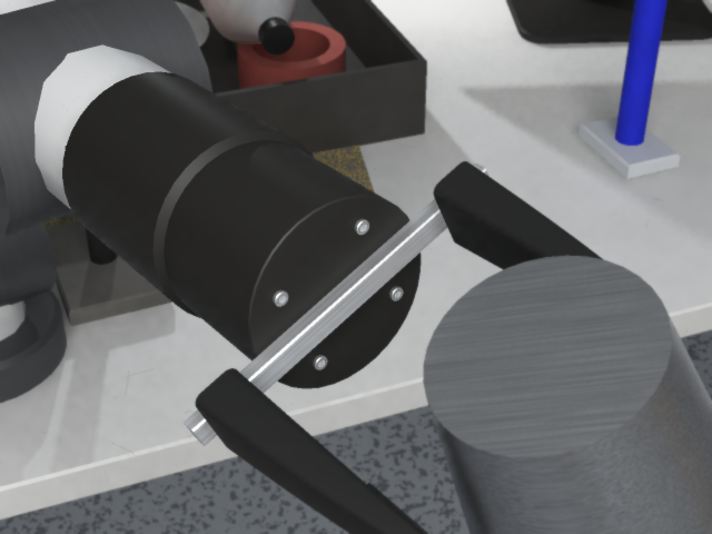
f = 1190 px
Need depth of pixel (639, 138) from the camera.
106.1 centimetres

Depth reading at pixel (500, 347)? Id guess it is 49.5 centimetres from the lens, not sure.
26.9 centimetres

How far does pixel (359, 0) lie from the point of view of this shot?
119.3 centimetres

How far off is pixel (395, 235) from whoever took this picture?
37.6 centimetres

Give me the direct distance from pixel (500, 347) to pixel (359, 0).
96.8 centimetres

